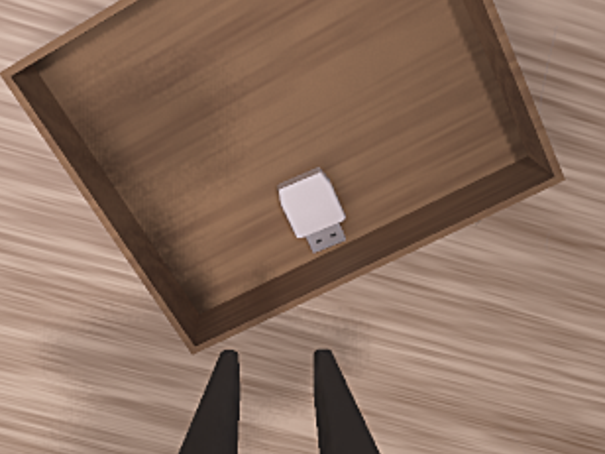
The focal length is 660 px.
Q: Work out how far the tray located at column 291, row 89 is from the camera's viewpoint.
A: I'd say 24.5 cm.
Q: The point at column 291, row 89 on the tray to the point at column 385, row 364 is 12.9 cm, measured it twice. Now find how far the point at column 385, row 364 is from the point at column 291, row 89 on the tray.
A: 12.9 cm, as you mentioned.
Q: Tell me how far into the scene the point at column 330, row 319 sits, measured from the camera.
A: 28.4 cm.
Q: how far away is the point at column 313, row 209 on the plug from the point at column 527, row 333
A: It comes to 11.2 cm.
